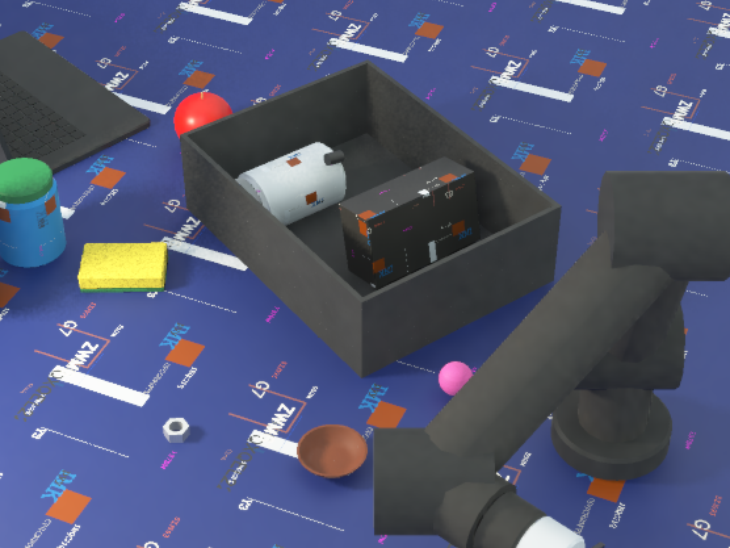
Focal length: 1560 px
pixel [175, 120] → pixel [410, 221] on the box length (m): 0.42
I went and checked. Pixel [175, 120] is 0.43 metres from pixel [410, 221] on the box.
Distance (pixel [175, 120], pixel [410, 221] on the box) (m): 0.43
